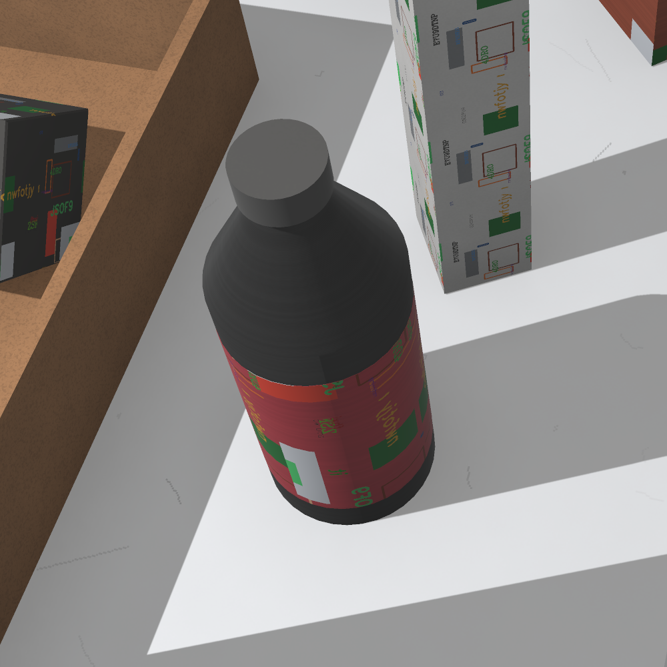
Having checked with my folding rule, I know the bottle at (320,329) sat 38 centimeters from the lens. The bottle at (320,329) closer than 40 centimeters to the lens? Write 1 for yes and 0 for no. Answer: 1
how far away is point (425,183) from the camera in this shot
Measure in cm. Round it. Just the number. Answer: 49
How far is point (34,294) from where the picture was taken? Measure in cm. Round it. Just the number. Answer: 55
